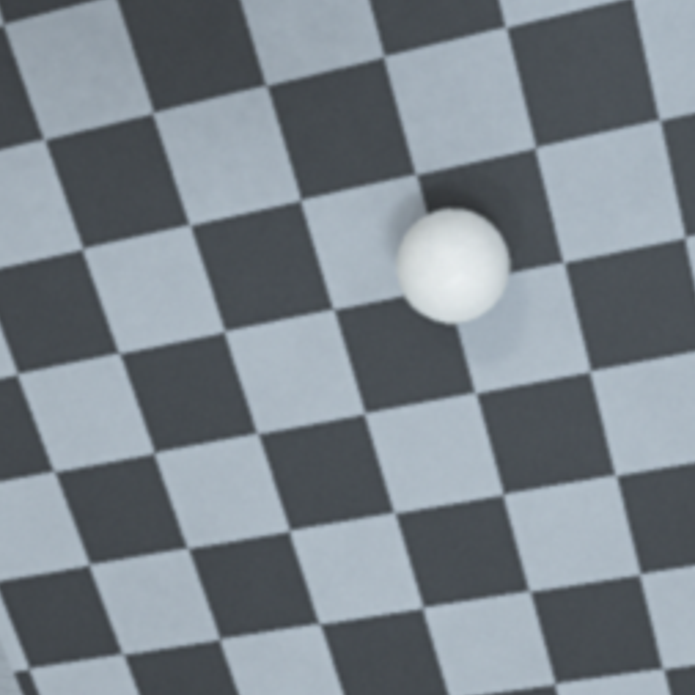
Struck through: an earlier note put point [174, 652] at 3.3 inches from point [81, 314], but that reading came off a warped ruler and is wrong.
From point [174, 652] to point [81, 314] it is 4.2 inches.
